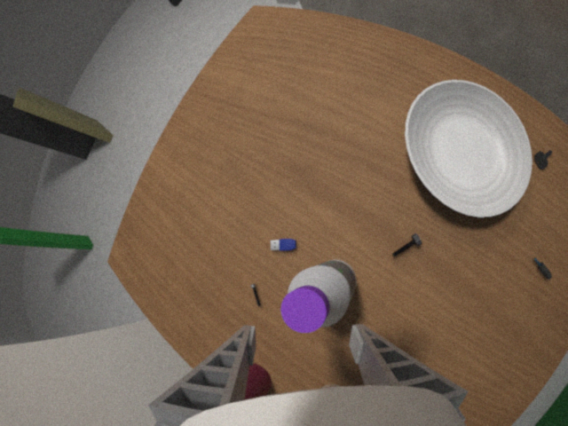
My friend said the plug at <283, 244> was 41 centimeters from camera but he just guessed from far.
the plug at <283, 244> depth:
29 centimeters
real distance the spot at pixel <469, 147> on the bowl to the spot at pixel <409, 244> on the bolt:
14 centimeters
